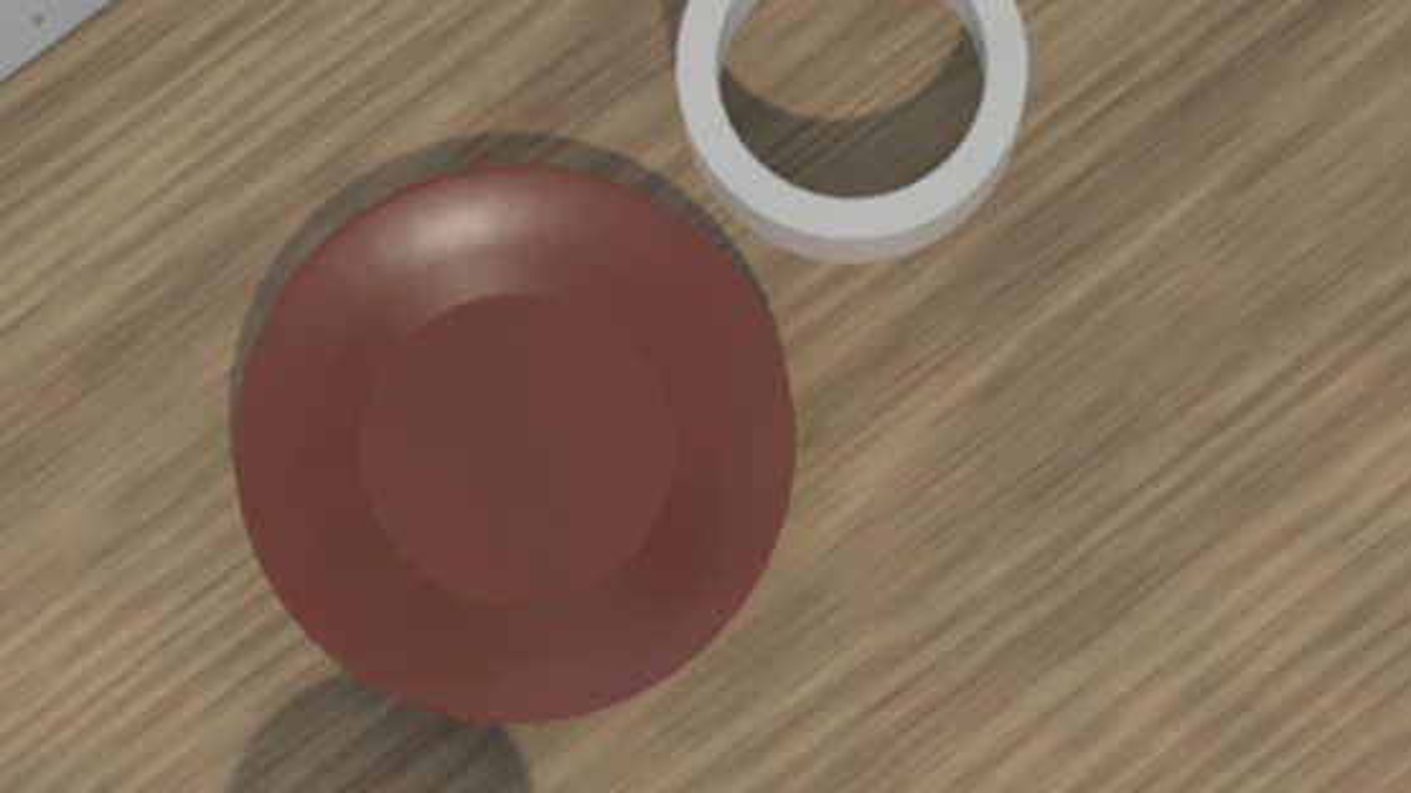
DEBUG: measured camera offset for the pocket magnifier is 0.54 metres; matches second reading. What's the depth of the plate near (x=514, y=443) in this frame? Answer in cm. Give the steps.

Actual span ≈ 15.7 cm
Opposite edges: (235, 444), (794, 444)
Span in the image = 794 - 235 = 559 px
Focal length ≈ 6070 px
Depth = focal length · actual span / span in the image = 6070 · 15.7 / 559 = 170.5 cm
